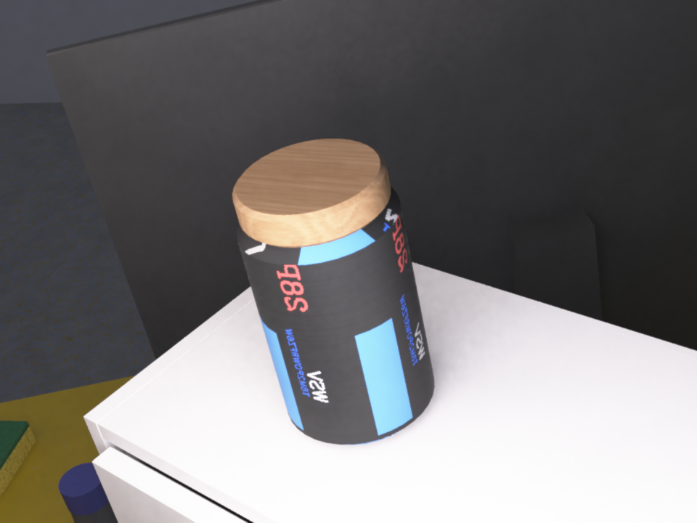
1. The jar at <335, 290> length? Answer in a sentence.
The span of the jar at <335, 290> along its longest direction is 13.1 centimetres.
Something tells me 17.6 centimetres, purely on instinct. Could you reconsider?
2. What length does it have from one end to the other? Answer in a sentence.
The overall length of the jar at <335, 290> works out to 13.1 centimetres.
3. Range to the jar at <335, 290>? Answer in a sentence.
The distance from the camera to the jar at <335, 290> is 44.4 centimetres.
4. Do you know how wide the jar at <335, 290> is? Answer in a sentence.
In reality, the jar at <335, 290> is 6.7 centimetres wide.
